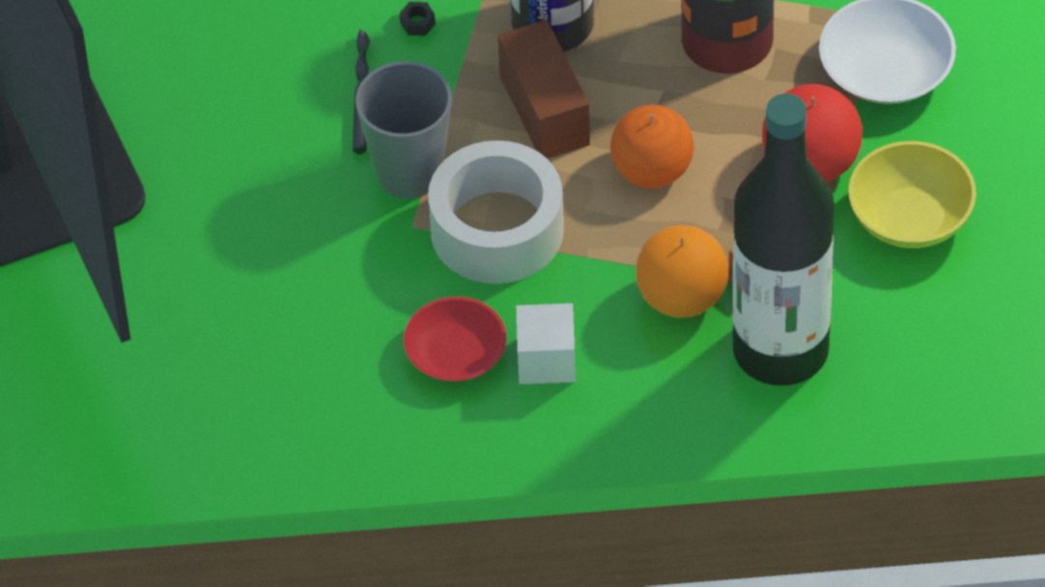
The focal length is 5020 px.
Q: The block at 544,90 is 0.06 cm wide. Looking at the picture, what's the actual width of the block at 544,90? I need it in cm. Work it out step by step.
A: 0.06 cm can't be right, so I'll go by the picture.
Depth ≈ 404.0 cm
Edges: (514, 104), (574, 75)
Apparent size = √((574 - 514)² + (104 - 75)²) = 67 px
Real size = depth · apparent size / focal length = 404.0 · 67 / 5020 = 5.4 cm
